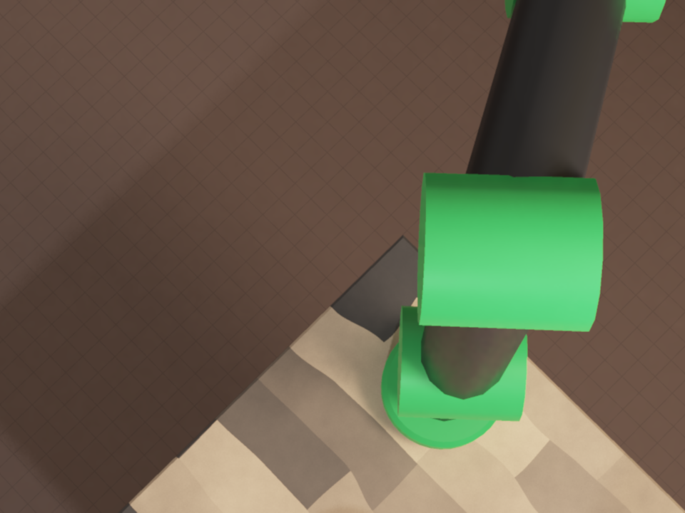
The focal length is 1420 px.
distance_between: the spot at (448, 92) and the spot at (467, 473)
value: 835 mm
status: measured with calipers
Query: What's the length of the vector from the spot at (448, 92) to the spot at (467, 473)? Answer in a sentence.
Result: The Euclidean distance from the spot at (448, 92) to the spot at (467, 473) measures 835 mm.
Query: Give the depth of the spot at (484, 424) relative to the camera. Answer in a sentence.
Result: The distance between the lens and the spot at (484, 424) is 1007 mm.
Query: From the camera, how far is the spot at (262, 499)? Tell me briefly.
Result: The camera depth at the spot at (262, 499) is 1032 mm.
